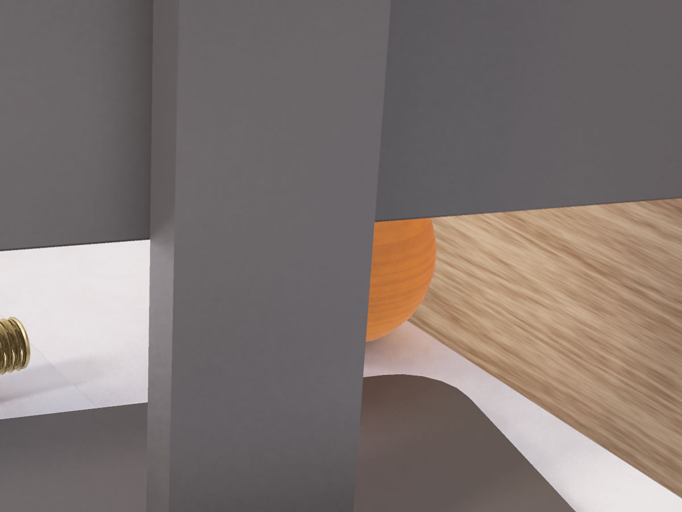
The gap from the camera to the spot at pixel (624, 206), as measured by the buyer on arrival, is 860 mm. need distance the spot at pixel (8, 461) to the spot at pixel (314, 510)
About 114 mm.
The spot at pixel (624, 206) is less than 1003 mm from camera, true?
Yes.
